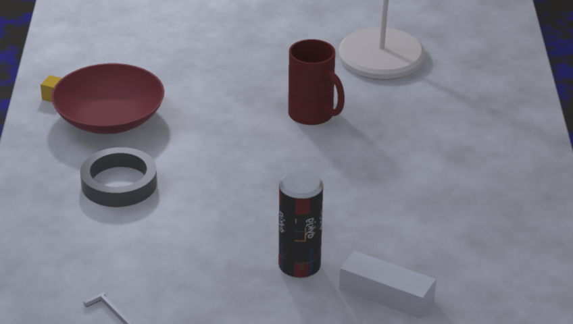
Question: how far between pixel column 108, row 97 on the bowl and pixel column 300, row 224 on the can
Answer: The distance from pixel column 108, row 97 on the bowl to pixel column 300, row 224 on the can is 0.49 metres.

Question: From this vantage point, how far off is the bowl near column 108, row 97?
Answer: The scene depth at the bowl near column 108, row 97 is 2.18 metres.

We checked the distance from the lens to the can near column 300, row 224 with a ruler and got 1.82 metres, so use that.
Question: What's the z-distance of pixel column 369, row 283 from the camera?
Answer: The range from the camera to pixel column 369, row 283 is 1.83 metres.

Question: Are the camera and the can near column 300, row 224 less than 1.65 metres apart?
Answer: no

